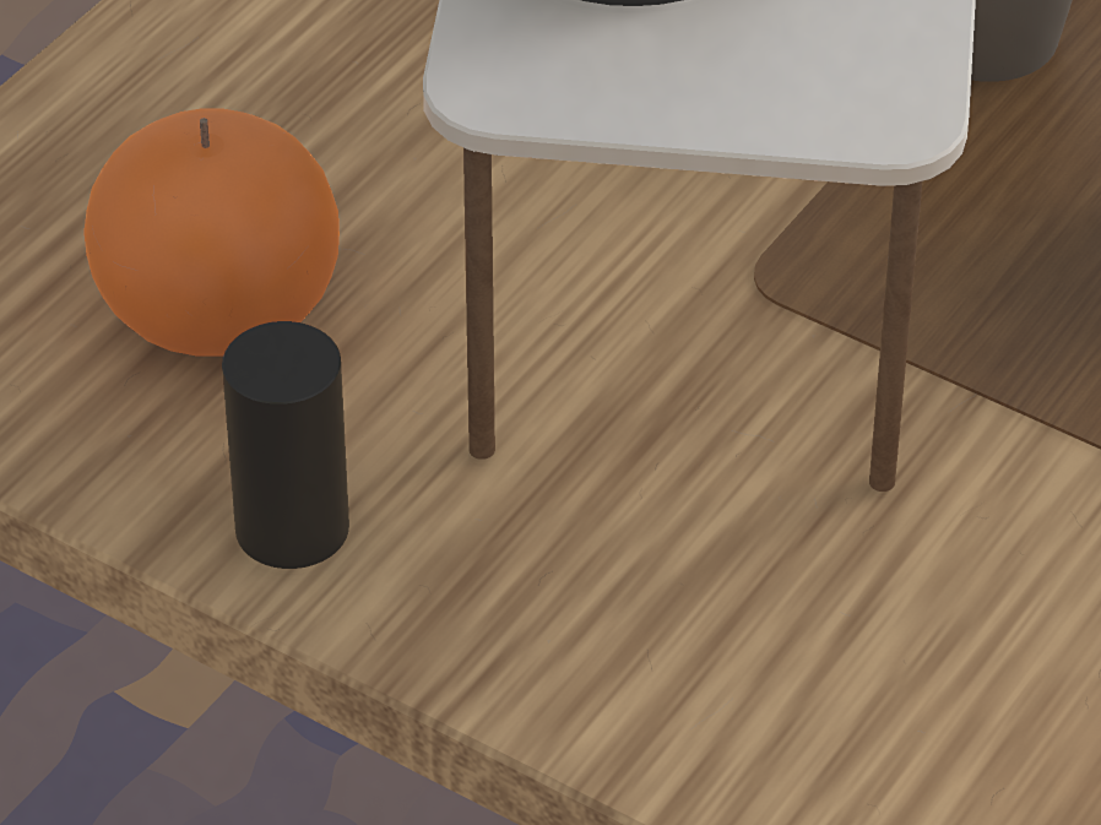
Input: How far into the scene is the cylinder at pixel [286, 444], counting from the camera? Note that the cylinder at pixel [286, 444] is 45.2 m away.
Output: About 45.2 inches, going by the photo. Is 45.2 m a typo?
